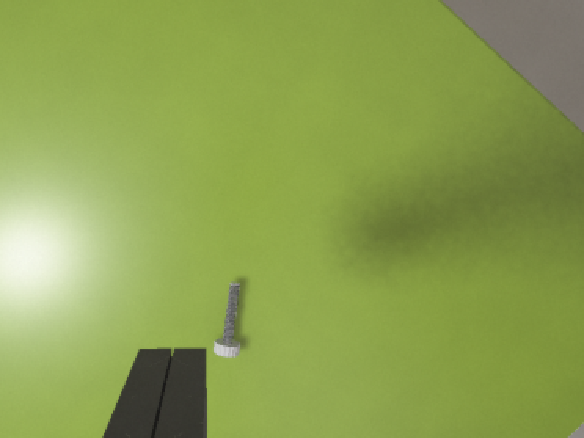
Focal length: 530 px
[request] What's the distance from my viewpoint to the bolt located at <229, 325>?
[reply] 23.7 centimeters
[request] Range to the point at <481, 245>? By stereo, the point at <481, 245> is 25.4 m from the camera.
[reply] About 25.4 centimeters, going by the photo. Is 25.4 m a typo?
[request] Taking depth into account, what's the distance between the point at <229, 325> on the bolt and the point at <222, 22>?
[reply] 13.4 centimeters
